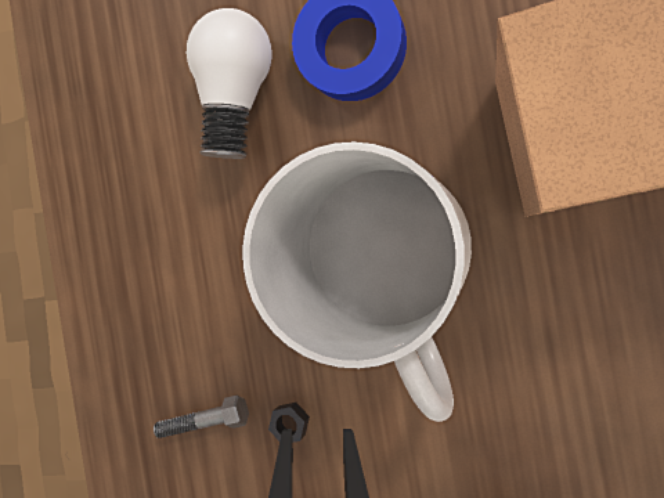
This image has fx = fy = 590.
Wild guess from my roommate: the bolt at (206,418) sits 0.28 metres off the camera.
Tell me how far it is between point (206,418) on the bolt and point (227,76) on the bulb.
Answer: approx. 0.19 metres
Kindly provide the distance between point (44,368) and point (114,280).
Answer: approx. 0.082 metres
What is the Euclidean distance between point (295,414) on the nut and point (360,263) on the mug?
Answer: approx. 0.091 metres
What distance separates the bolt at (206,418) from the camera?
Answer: approx. 0.335 metres
